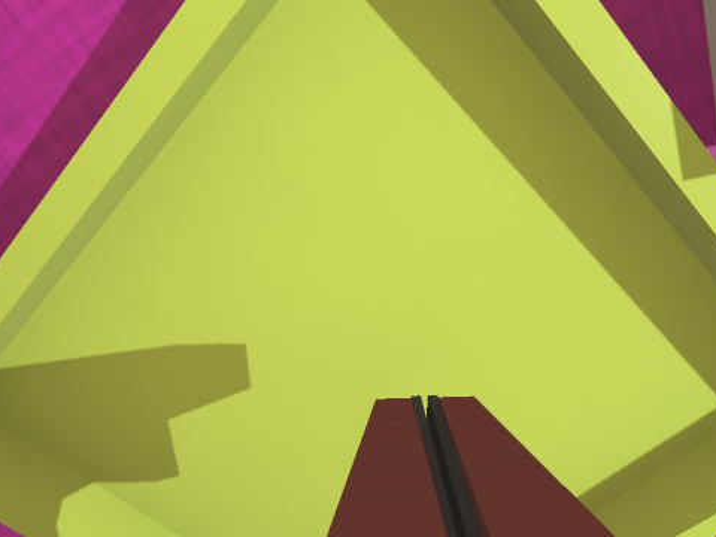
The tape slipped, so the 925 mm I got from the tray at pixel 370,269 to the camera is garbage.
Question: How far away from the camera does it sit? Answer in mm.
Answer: Roughly 107 mm from the viewpoint.

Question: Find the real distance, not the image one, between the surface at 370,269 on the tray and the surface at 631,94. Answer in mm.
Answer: Roughly 61 mm in a straight line.

